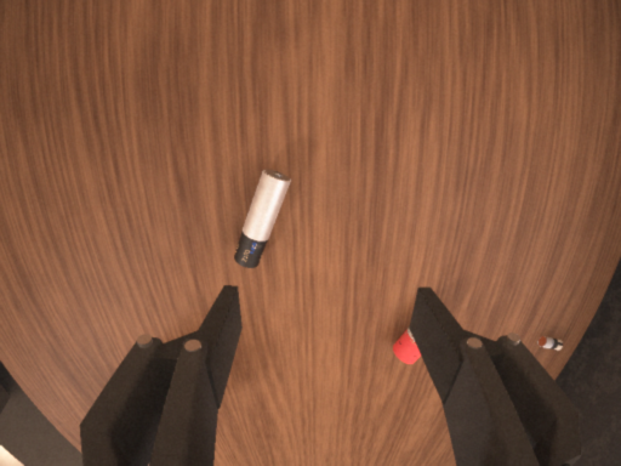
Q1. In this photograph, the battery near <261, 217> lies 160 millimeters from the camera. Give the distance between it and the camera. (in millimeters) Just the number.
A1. 160

